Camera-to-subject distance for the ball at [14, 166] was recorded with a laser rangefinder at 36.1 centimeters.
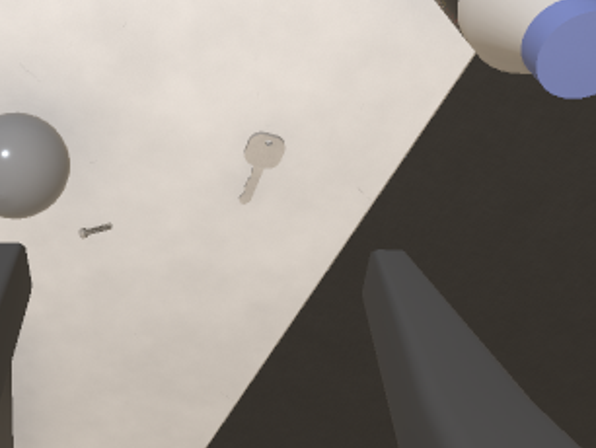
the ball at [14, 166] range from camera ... 36.1 centimeters
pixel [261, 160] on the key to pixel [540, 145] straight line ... 99.1 centimeters
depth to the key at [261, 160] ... 44.1 centimeters
